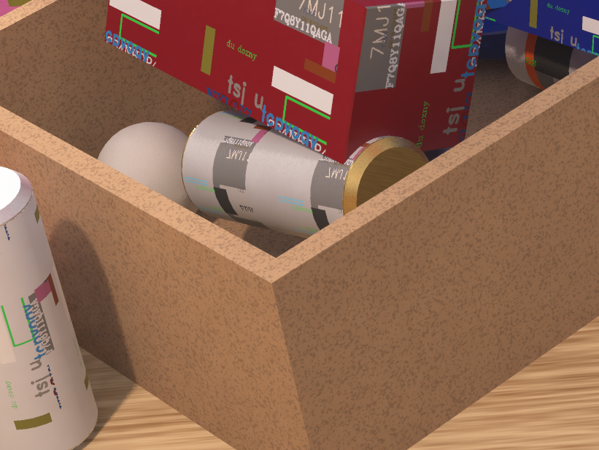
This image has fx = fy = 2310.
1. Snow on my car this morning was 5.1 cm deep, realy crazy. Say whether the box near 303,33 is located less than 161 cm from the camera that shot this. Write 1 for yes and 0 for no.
1
